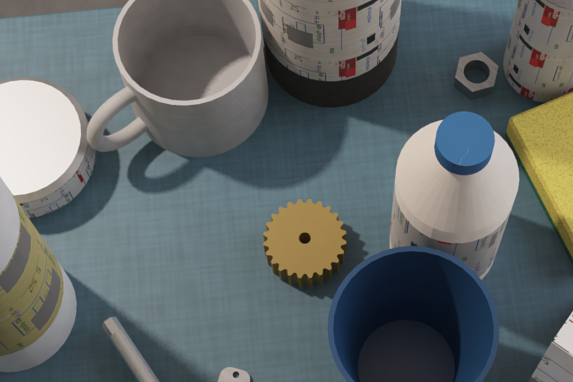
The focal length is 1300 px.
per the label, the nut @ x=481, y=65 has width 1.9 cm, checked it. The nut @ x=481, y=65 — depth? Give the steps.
True size = 1.9 cm (your figure)
Opposite edges: (456, 71), (494, 80)
Size in pixels = √((494 - 456)² + (80 - 71)²) = 39 px
Depth = focal length · true size / size in pixels = 1300 · 1.9 / 39 = 63.3 cm
